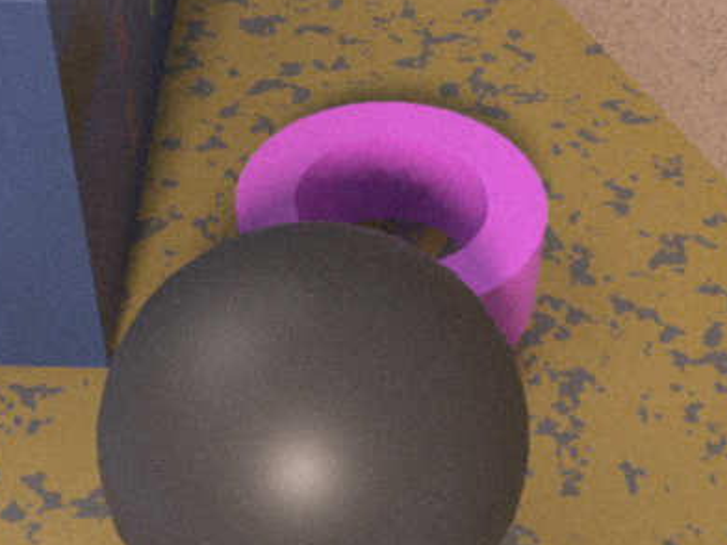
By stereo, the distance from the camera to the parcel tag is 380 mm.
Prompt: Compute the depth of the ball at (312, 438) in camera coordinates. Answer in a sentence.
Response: The camera sees the ball at (312, 438) at a depth of 165 mm.

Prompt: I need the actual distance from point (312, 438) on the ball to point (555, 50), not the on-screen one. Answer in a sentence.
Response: As the crow flies, point (312, 438) on the ball to point (555, 50) is 158 mm.

